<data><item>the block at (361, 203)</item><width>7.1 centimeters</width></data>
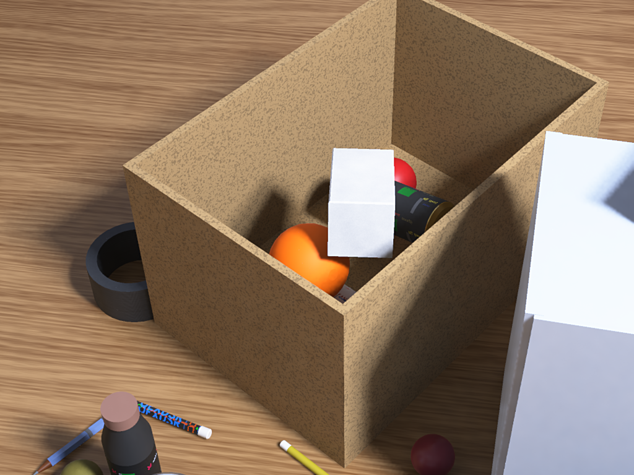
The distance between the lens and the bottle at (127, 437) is 110.4 centimeters.
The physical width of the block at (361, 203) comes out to 7.1 centimeters.
